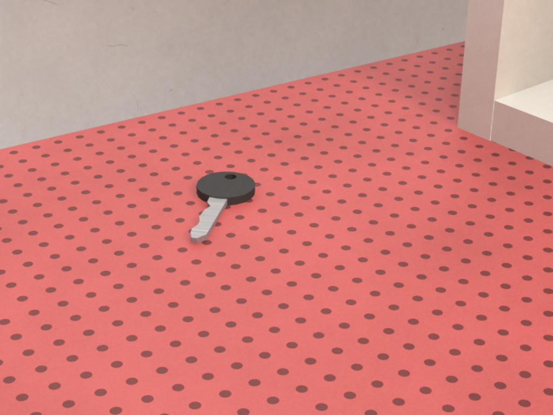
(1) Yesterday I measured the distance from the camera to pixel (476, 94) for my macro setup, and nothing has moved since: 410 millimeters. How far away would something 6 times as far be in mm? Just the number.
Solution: 2460
